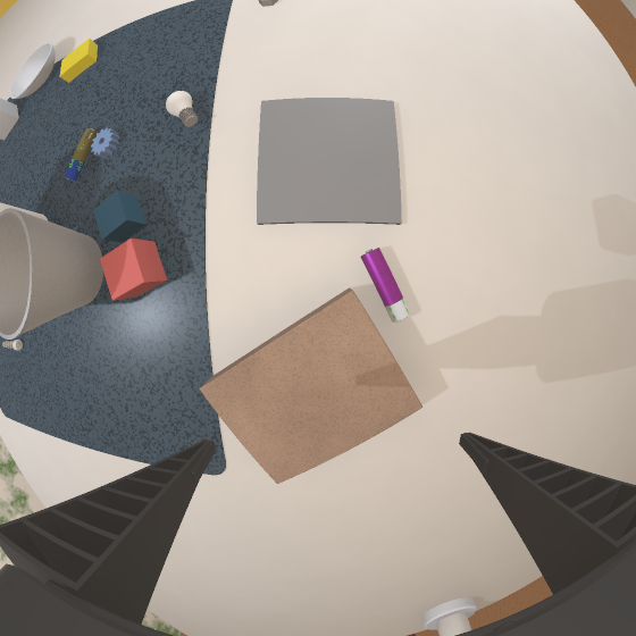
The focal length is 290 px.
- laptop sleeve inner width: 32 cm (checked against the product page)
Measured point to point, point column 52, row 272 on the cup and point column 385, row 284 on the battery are 22.4 cm apart.
